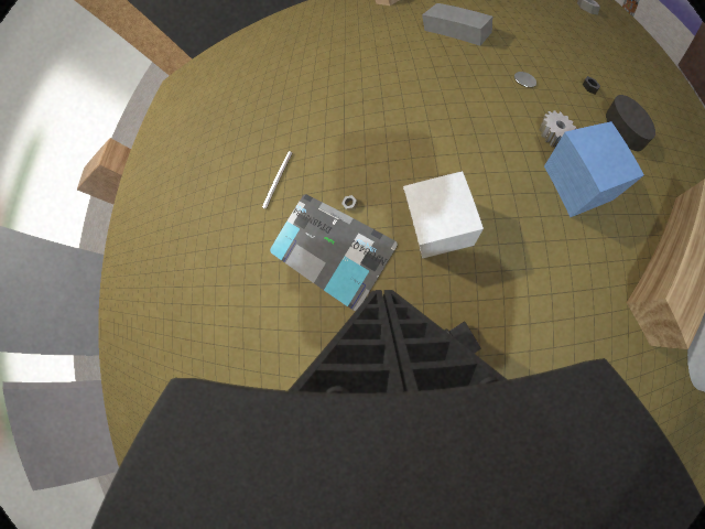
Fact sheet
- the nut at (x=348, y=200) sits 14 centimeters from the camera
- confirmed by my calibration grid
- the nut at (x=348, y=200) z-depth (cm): 14
